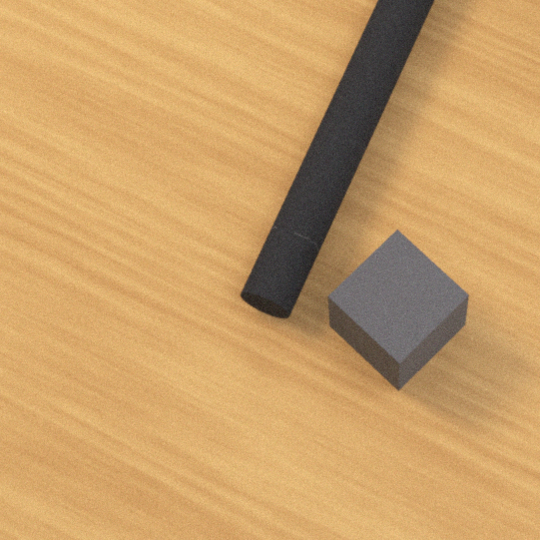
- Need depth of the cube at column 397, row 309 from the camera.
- 1022 millimetres
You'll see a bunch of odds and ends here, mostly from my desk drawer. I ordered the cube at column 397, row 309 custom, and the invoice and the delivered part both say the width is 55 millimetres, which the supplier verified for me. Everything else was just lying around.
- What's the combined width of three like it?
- 165 millimetres
